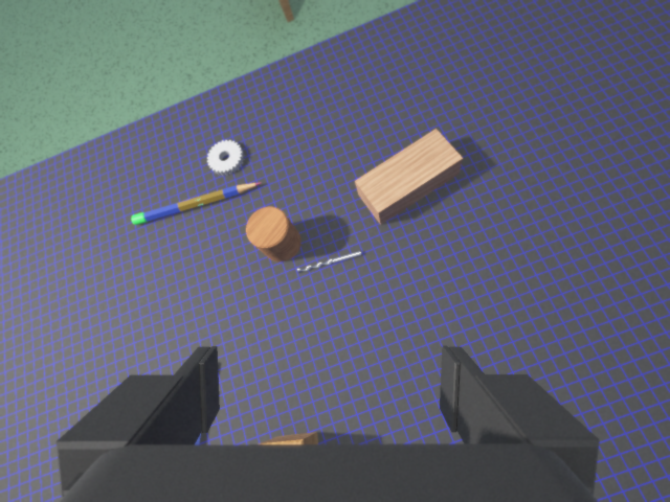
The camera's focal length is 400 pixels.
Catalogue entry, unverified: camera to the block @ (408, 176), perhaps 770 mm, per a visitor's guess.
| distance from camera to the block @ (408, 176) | 352 mm |
